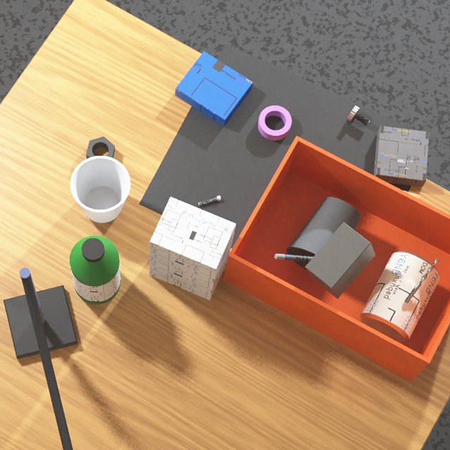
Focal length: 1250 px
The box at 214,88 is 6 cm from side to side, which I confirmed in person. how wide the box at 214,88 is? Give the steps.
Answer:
Physical size = 6.0 cm (as stated)
Answer: 6.0 cm
